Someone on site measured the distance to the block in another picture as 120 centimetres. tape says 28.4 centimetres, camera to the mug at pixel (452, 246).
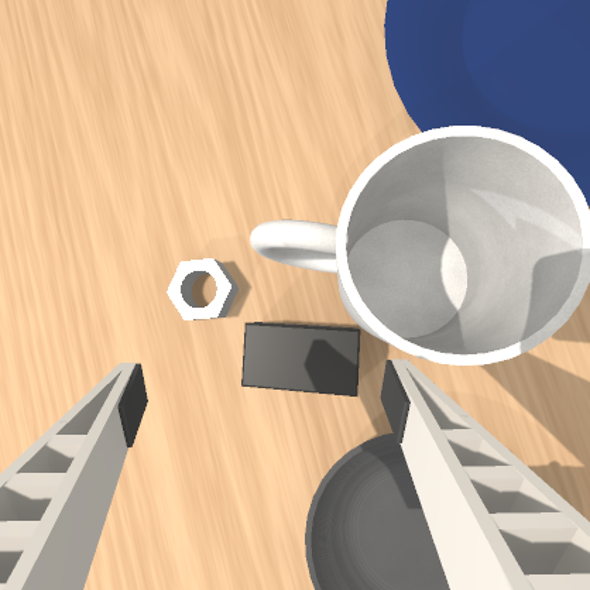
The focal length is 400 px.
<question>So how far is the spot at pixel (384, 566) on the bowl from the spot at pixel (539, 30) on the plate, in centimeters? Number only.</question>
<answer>37.7</answer>
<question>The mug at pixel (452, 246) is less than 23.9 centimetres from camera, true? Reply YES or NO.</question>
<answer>NO</answer>
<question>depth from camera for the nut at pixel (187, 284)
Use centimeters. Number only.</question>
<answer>29.6</answer>
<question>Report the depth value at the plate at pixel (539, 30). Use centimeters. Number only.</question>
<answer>28.6</answer>
